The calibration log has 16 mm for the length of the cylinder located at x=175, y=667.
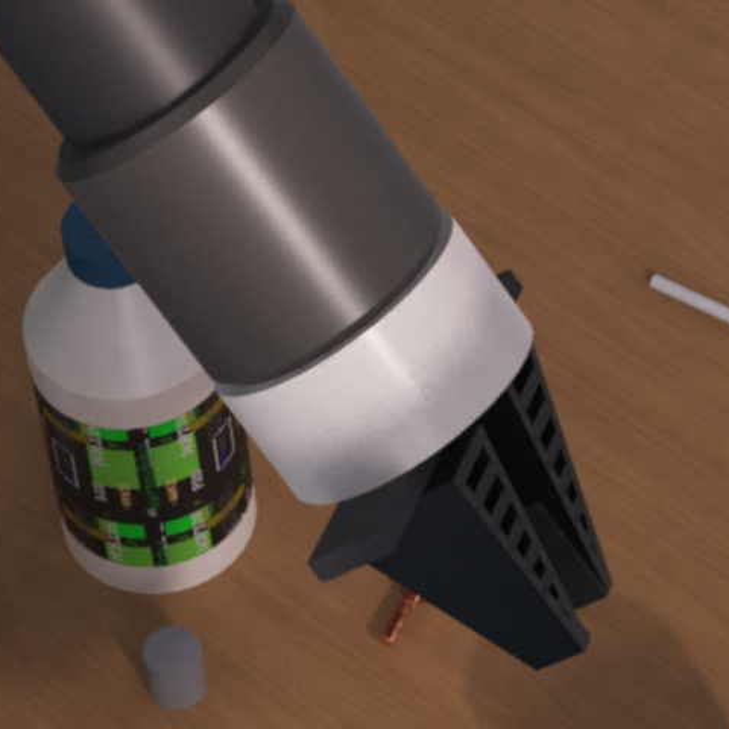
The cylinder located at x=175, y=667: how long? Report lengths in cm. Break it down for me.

Physical span ≈ 1.6 cm, as given
Answer: 1.6 cm
